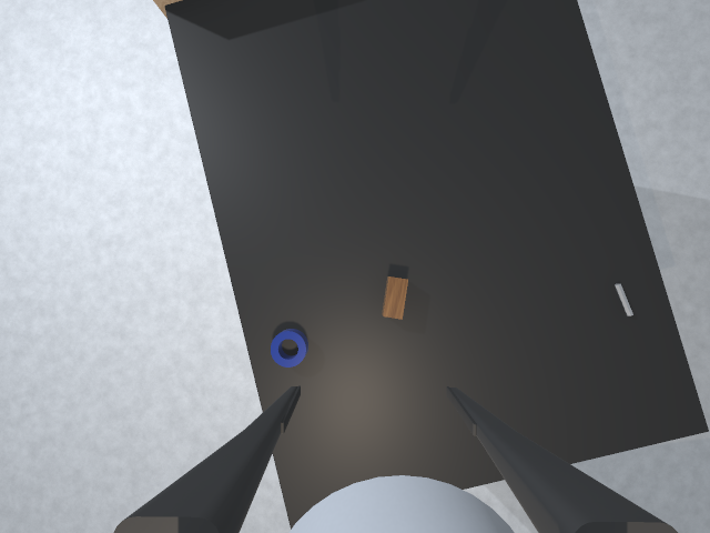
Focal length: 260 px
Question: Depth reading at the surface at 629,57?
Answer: About 132.5 cm

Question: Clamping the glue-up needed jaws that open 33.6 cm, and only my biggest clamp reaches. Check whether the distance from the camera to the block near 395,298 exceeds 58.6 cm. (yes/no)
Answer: No

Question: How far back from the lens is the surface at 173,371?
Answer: About 135.7 cm

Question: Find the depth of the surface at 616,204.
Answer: About 42 cm

